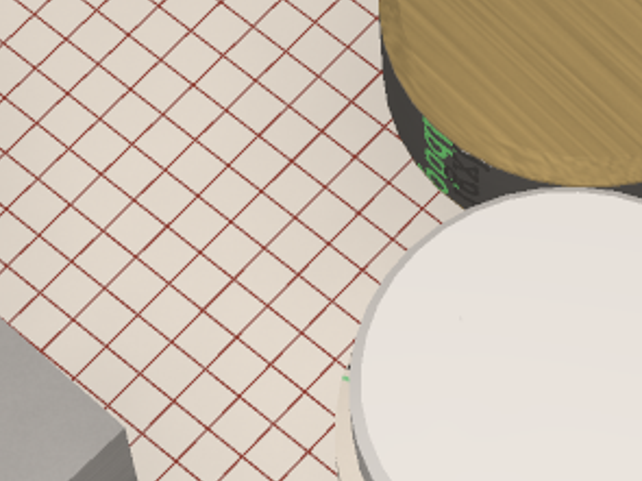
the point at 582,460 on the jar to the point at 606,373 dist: 0.6 inches
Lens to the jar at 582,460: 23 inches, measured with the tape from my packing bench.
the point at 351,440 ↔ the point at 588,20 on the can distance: 6.1 inches
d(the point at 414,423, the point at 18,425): 5 inches
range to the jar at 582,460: 23 inches
